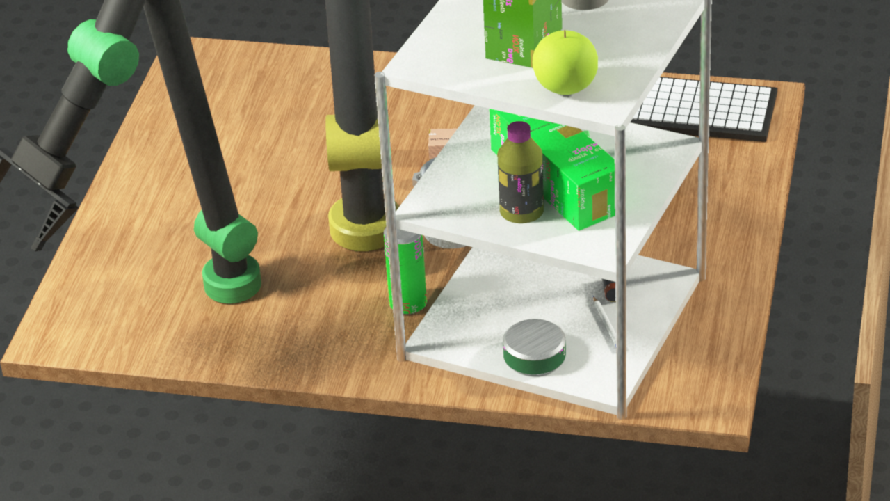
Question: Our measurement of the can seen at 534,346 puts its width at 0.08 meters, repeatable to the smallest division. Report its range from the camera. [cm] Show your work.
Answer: Physical size ≈ 8.0 cm (given)
Endpoints: (503, 347), (565, 347)
Size in pixels = 565 - 503 = 62 px
Focal length ≈ 2530 px
Depth = focal length · physical size / size in pixels = 2530 · 8.0 / 62 = 326.5 cm
